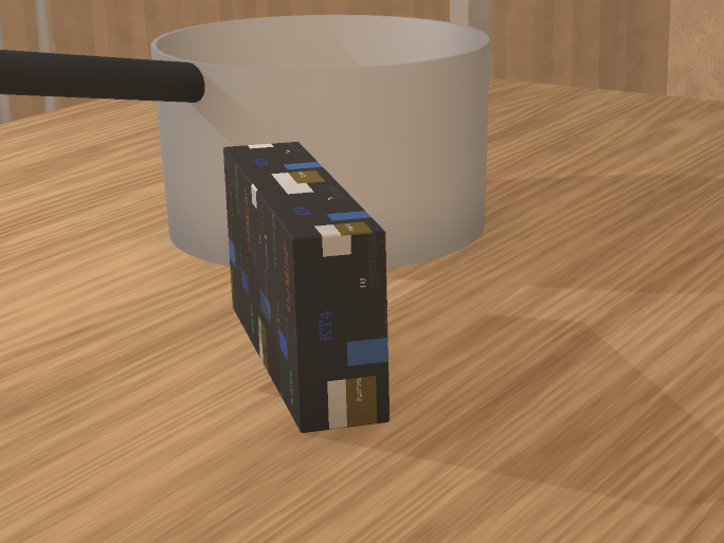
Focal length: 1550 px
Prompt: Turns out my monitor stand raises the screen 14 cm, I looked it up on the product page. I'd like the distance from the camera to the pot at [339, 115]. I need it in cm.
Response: The camera sees the pot at [339, 115] at a depth of 84.6 cm.

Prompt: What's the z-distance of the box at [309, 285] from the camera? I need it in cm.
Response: The box at [309, 285] is at a depth of 64.3 cm.

